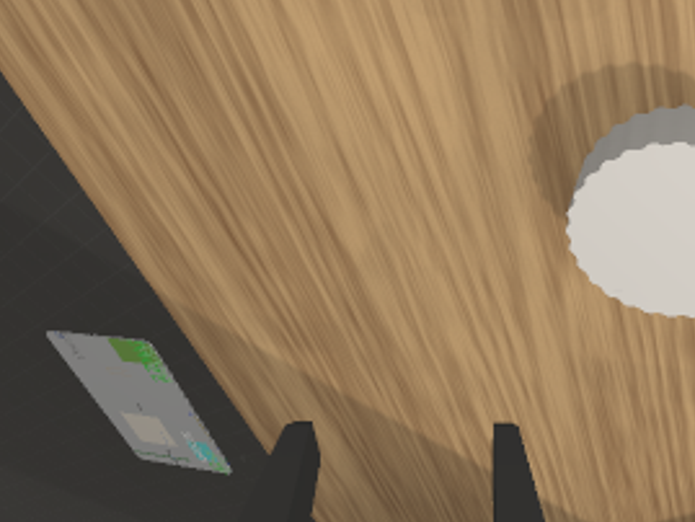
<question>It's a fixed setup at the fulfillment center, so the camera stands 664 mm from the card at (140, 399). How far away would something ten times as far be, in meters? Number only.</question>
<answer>6.64</answer>
